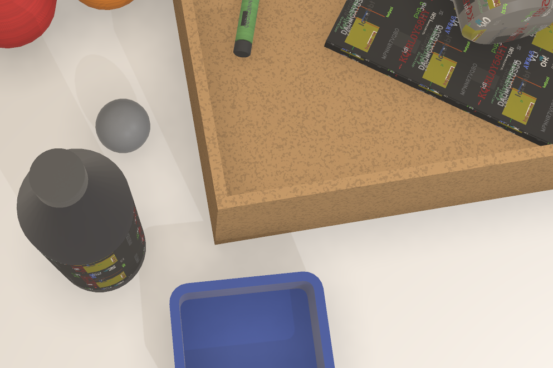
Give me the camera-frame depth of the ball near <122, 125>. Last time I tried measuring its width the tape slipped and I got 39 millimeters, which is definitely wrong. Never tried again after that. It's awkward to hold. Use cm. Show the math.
True size ~ 4.1 cm
Opposite edges: (99, 114), (147, 138)
Apparent size = sqrt((147 - 99)**2 + (138 - 114)**2) = 54 px
Focal length ~ 840 px
Distance = focal length * true size / apparent size = 840 * 4.1 / 54 = 63.8 cm
